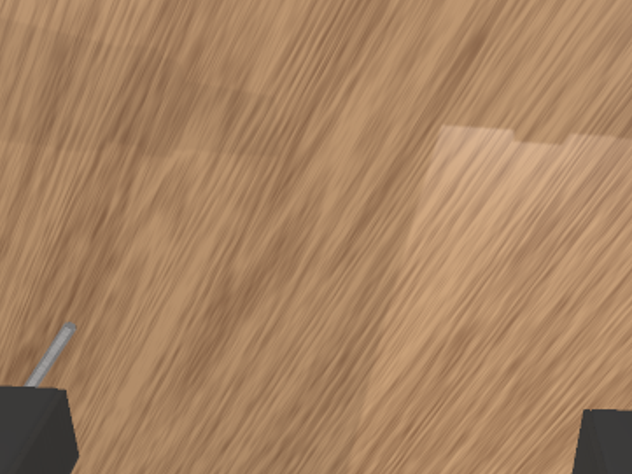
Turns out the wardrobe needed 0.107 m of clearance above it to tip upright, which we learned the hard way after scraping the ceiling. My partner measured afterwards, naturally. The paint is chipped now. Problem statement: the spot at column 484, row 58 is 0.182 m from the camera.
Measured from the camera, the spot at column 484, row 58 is 0.182 m away.
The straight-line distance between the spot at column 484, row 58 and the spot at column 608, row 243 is 0.058 m.
